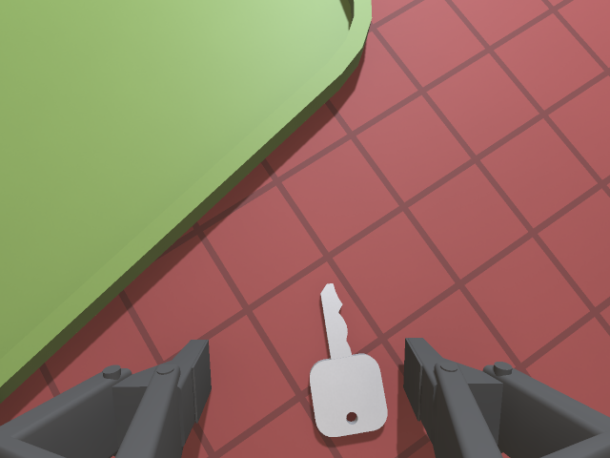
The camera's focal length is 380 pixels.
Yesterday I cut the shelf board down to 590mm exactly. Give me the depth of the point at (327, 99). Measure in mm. I'd say 154mm.
